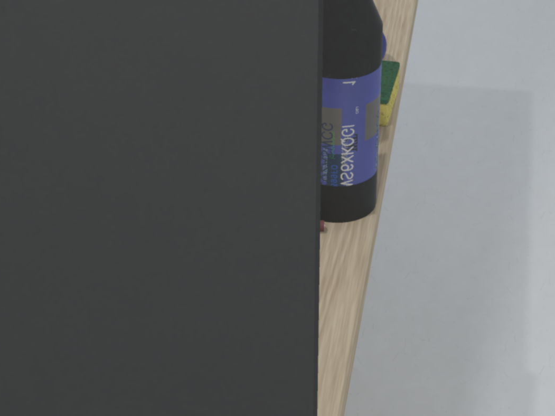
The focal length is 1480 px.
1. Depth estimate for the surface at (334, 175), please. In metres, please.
1.35 metres
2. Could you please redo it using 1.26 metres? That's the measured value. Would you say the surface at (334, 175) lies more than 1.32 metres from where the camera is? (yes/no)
no
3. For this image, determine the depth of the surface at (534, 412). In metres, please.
1.93 metres
